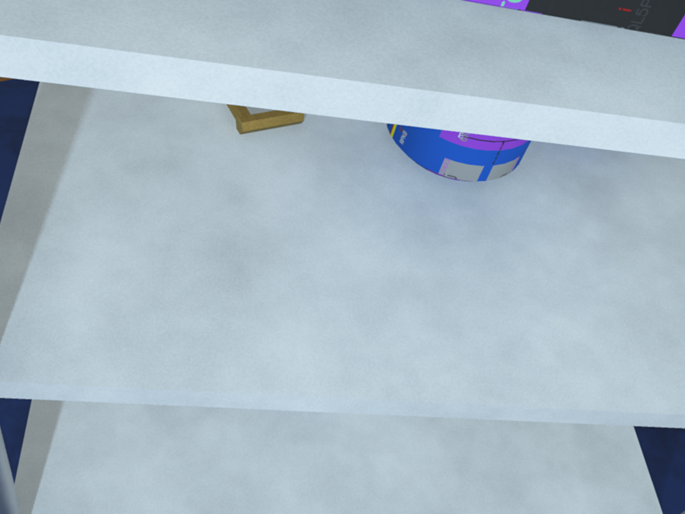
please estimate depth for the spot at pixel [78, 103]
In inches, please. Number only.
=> 14.7
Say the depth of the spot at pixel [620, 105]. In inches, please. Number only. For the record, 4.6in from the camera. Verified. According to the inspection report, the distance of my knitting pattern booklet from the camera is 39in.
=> 4.6
